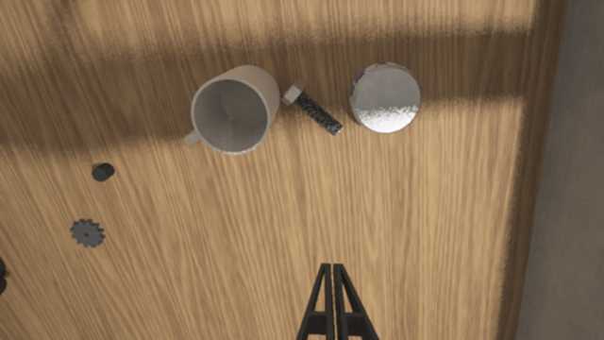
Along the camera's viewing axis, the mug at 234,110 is 44.2 centimetres out.
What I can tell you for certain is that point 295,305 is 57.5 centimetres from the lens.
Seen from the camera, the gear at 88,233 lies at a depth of 51.9 centimetres.
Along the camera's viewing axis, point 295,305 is 57.5 centimetres out.
